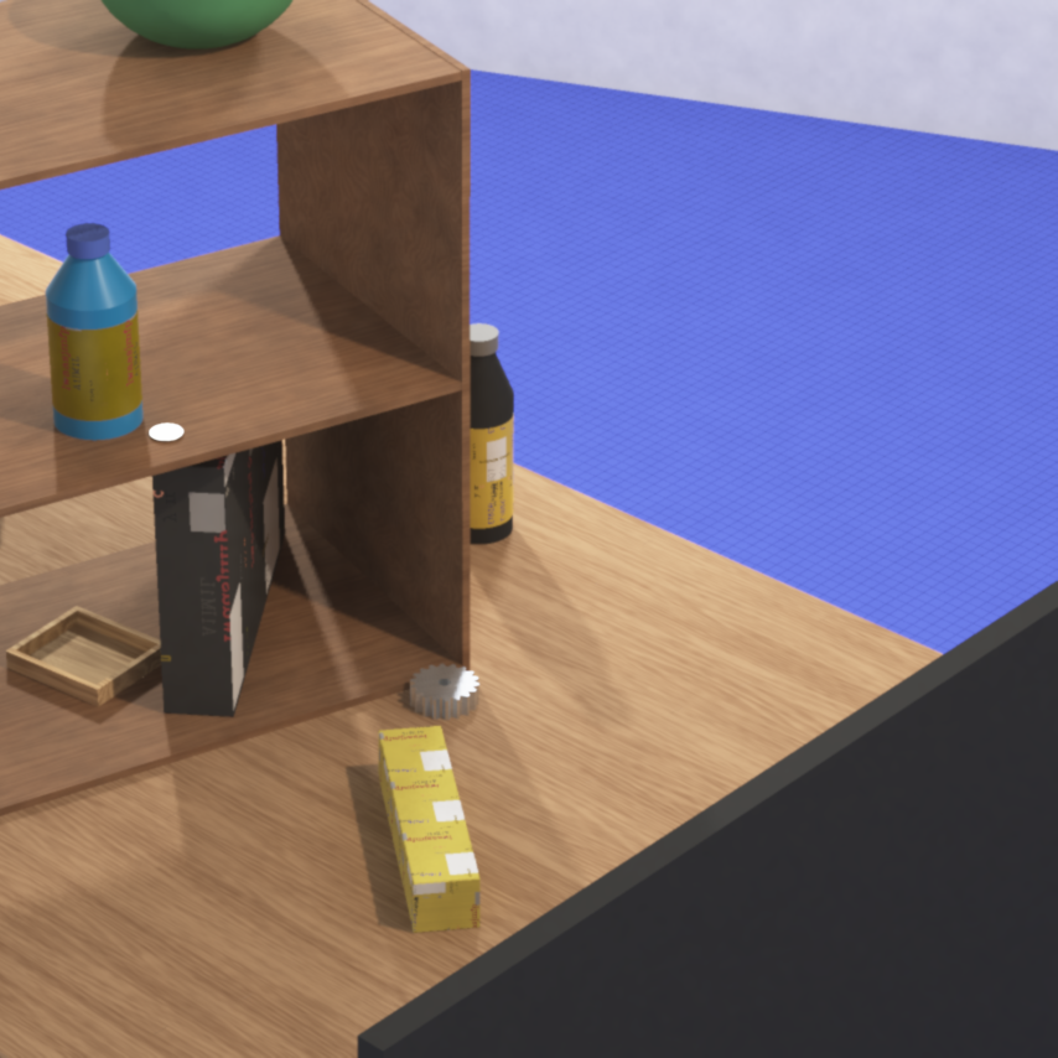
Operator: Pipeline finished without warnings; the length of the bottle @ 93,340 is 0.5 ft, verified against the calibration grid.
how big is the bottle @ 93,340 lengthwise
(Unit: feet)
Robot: 0.5 ft
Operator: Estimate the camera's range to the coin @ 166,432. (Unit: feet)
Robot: 8.3 ft
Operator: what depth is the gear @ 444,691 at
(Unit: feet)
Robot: 8.7 ft
